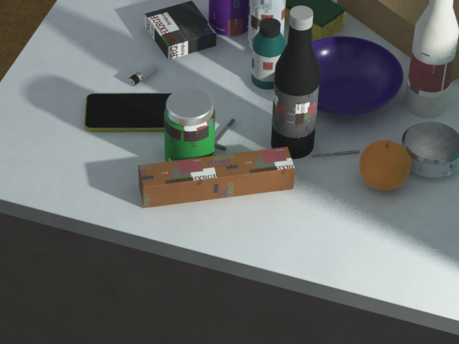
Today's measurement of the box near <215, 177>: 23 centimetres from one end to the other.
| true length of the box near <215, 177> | 23 centimetres. |
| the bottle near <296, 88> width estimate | 6 centimetres. |
